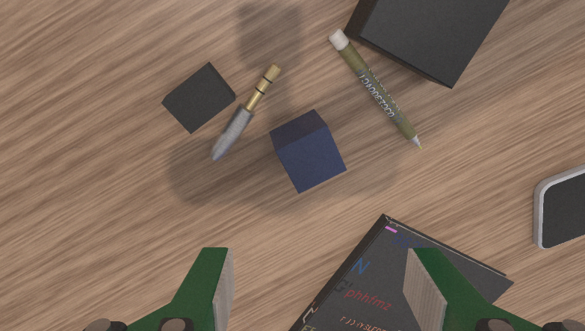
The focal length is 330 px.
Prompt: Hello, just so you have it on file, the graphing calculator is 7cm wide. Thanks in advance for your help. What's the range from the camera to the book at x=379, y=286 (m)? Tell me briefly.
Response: I'd estimate 0.263 metres.

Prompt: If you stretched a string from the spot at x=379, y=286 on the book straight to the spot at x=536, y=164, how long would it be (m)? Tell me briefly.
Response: It's about 0.15 metres.

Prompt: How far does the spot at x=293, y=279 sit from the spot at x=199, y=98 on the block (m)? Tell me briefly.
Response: Around 0.16 metres.

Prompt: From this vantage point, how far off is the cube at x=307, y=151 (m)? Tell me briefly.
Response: It's 0.176 metres away.

